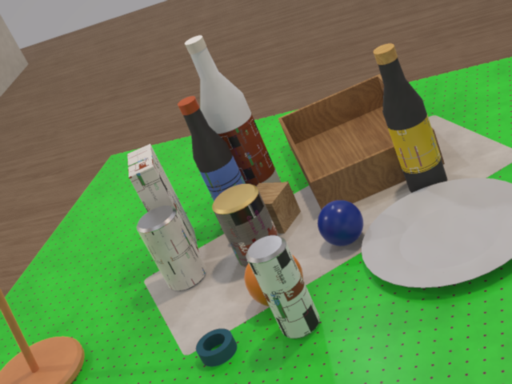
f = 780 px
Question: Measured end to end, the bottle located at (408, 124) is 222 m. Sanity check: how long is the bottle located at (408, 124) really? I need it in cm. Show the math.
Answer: 222 m can't be right, so I'll go by the picture.
Depth ≈ 113.0 cm
Endpoints: (382, 46), (429, 185)
Span in the image = √((429 − 382)² + (185 − 46)²) = 147 px
Real span = depth × span in the image / focal length = 113.0 × 147 / 780 = 21.3 cm
